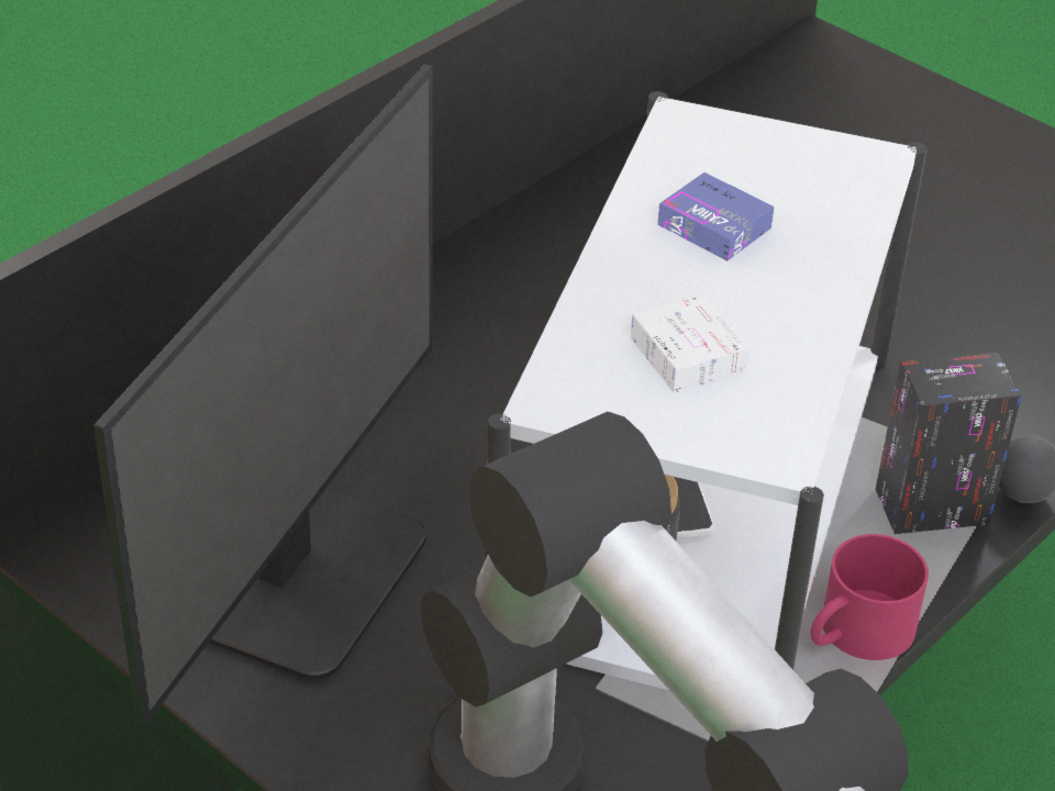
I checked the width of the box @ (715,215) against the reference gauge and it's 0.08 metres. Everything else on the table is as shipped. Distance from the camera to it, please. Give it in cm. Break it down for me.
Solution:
Physical size = 8.0 cm (from the question)
Edge pixels: (671, 194), (757, 237)
Size in pixels = sqrt((757 - 671)^2 + (237 - 194)^2) = 96 px
Focal length: about 2070 px
Depth = focal length * physical size / size in pixels = 2070 * 8.0 / 96 = 172.5 cm
